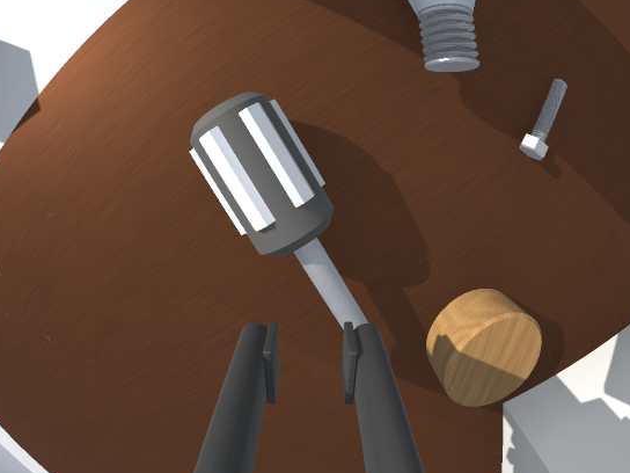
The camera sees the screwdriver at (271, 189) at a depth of 8.2 cm.
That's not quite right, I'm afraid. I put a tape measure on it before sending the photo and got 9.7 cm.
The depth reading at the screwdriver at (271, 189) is 9.7 cm.
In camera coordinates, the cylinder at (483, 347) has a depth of 11.9 cm.
